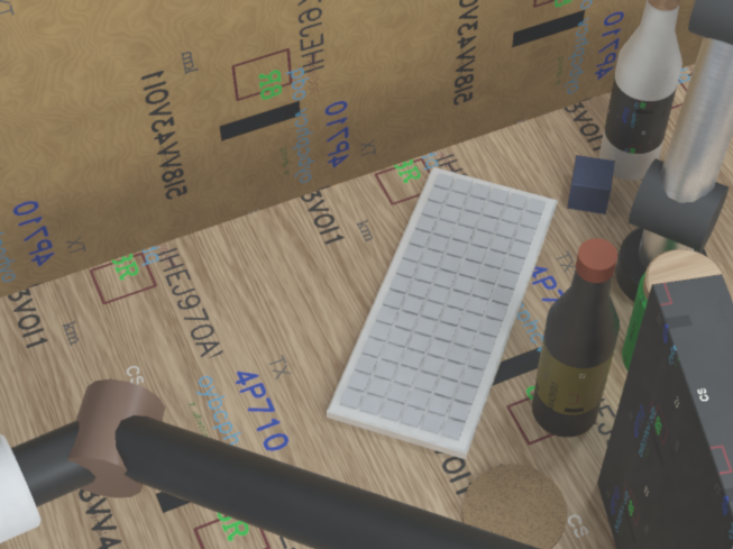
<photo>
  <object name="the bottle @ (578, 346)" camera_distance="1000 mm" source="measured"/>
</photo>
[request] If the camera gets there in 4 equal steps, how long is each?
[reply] 250 mm
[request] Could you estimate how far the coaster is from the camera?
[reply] 1069 mm
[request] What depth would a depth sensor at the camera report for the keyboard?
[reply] 1154 mm
